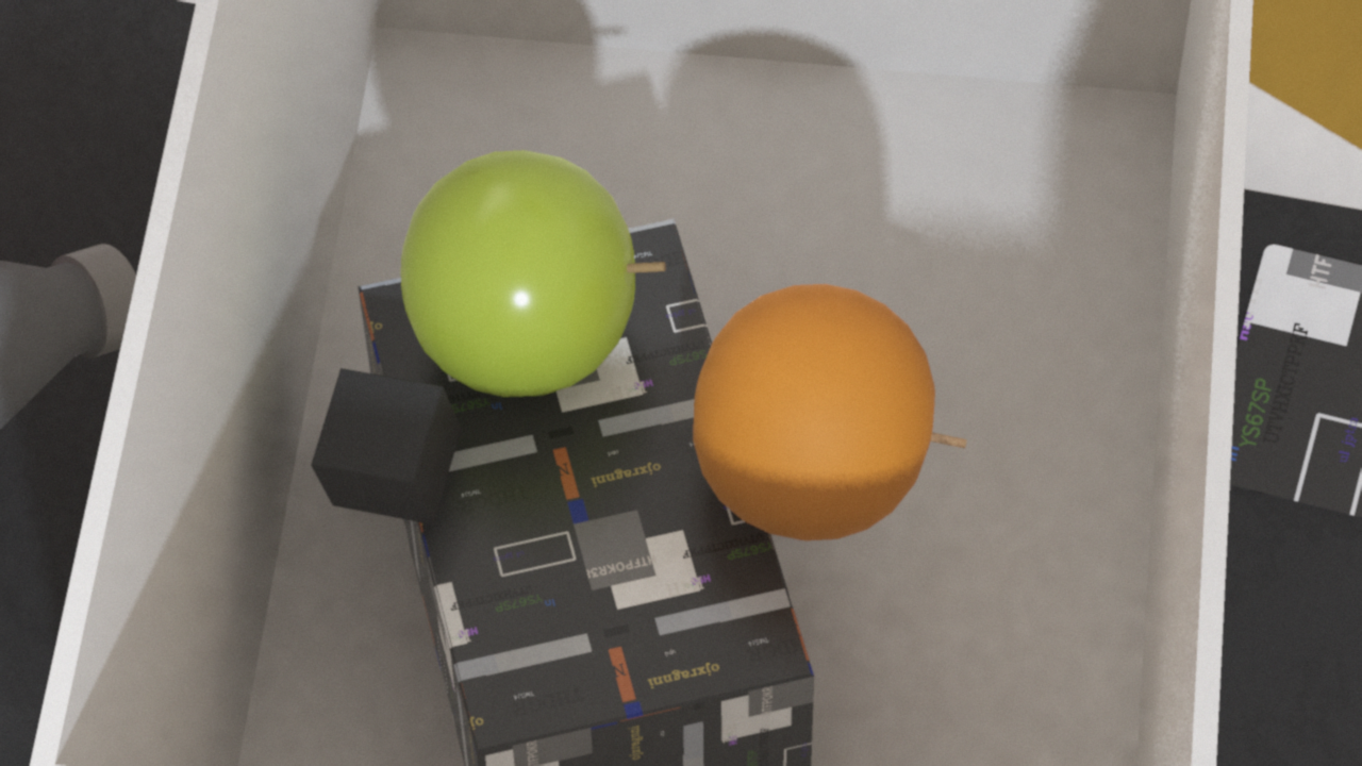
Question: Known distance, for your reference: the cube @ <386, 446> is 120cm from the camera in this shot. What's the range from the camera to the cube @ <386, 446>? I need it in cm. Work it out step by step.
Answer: Distance = 120.0 cm (from the question)
So the depth is 120.0 cm.
